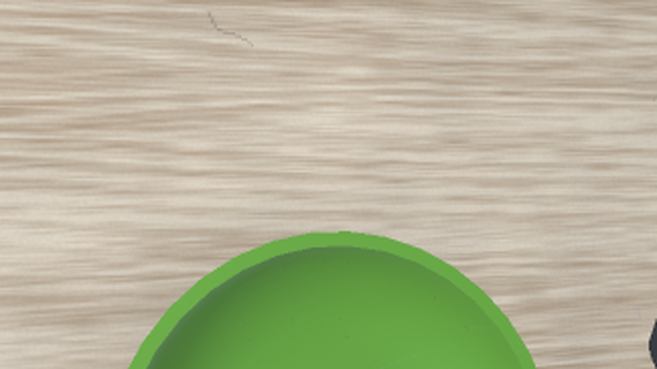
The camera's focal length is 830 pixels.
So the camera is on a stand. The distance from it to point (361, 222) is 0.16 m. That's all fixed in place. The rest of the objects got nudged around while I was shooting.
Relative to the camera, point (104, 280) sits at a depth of 0.146 m.
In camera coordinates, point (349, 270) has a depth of 0.145 m.
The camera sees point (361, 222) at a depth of 0.16 m.
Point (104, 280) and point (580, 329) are 0.093 m apart.
